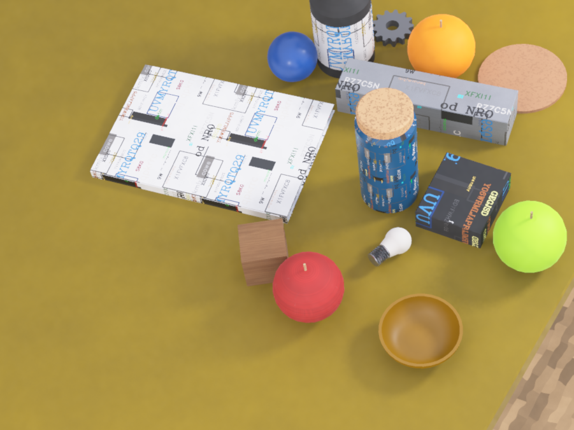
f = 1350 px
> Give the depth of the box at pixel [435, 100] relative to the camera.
1.45 meters
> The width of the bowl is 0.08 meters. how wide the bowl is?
0.08 meters
